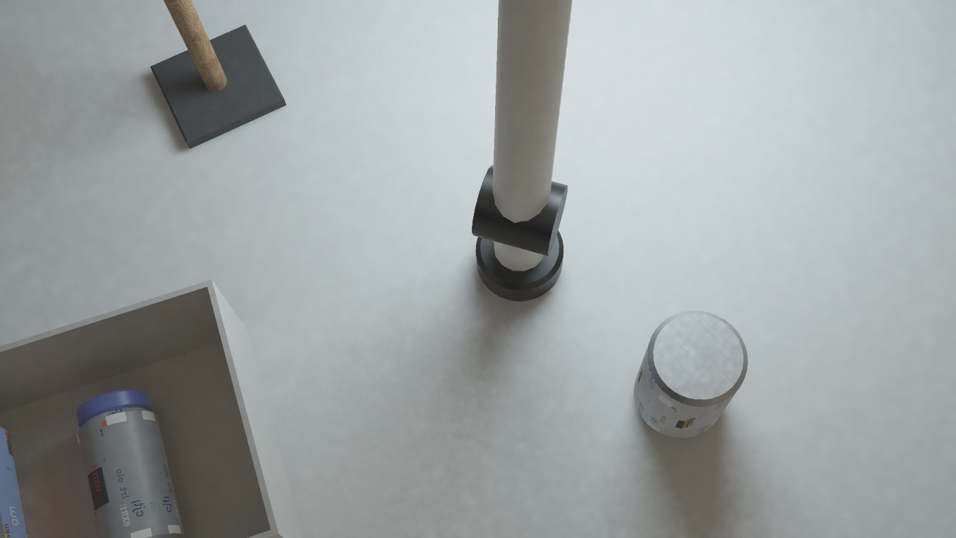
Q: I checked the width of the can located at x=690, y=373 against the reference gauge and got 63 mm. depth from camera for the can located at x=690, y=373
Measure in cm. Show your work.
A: Real size = 6.3 cm (your figure)
Edge pixels: (643, 358), (736, 391)
Size in pixels = √((736 − 643)² + (391 − 358)²) = 99 px
Focal length ≈ 1120 px
Distance from the camera = focal length × real size ÷ size in pixels = 1120 × 6.3 ÷ 99 = 71.3 cm
